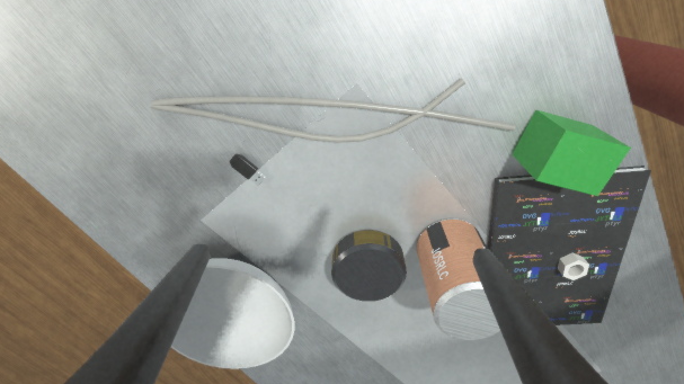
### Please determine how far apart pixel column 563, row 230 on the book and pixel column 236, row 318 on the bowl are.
16.3 inches.

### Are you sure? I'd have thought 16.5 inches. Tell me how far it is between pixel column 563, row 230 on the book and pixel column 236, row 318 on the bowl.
16.3 inches.

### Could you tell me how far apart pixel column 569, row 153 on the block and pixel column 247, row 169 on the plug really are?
11.8 inches.

